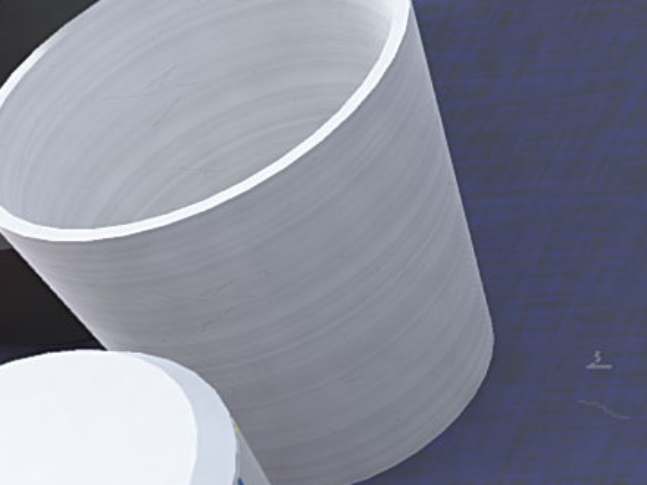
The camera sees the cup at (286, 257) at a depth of 20.4 inches.
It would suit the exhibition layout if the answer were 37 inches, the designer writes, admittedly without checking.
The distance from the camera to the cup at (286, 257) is 20.4 inches.
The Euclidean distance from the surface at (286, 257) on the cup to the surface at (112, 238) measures 1.2 inches.
